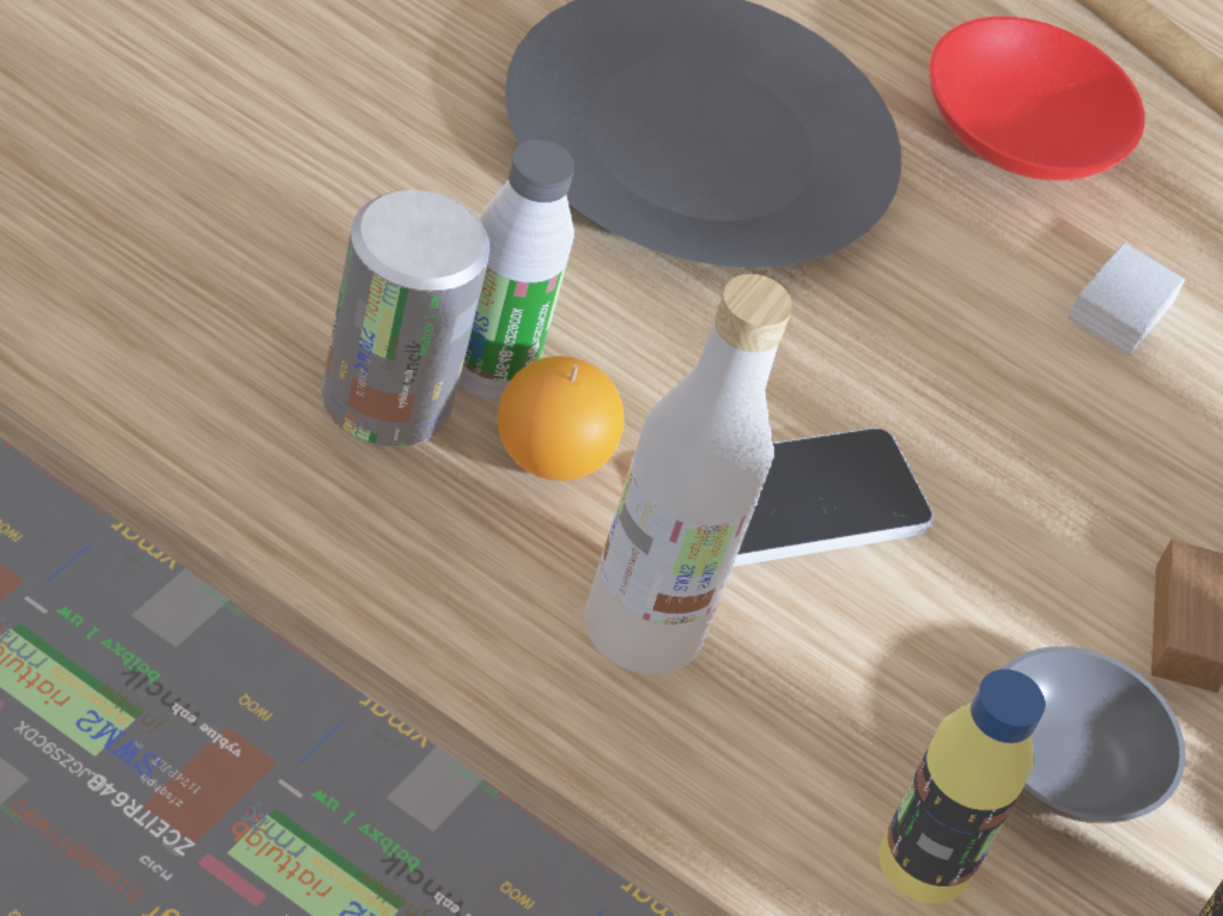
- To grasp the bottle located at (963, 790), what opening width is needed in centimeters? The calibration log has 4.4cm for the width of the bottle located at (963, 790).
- 4.4cm
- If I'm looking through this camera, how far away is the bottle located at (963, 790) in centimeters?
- 120.5cm
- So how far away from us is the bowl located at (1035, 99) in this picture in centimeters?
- 167.4cm
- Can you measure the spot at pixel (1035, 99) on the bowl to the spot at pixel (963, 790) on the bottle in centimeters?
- 59.4cm
